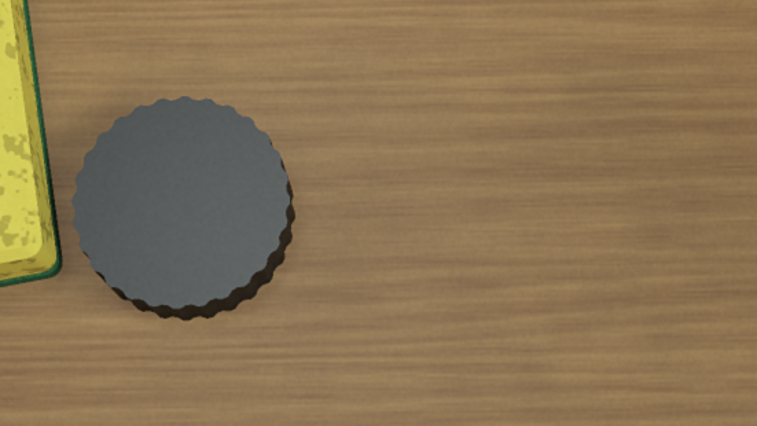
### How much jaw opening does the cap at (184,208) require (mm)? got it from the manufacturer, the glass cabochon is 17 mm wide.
46

